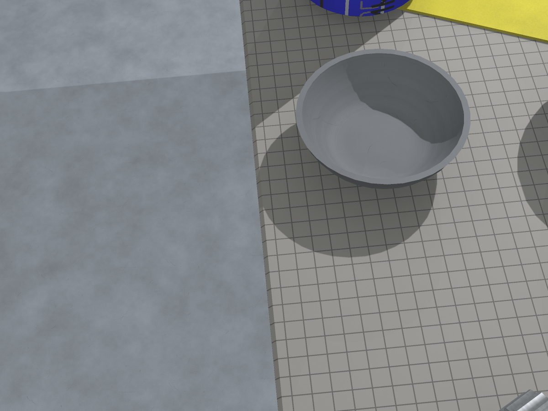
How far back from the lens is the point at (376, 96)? 41.8cm
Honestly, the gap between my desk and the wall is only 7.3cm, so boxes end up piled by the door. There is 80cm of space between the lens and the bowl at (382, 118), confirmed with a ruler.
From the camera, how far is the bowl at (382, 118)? 80cm
